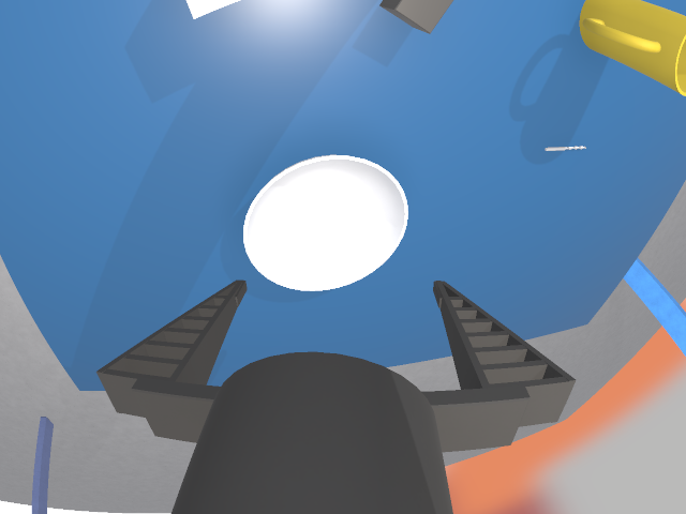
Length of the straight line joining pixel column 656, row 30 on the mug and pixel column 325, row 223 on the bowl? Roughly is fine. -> approx. 34 cm
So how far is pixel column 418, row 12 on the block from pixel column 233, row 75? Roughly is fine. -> approx. 13 cm
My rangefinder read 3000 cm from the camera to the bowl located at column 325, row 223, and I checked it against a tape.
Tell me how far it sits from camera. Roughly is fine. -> I think there's been a mix-up: it looks like 35 cm, not 3000 cm.
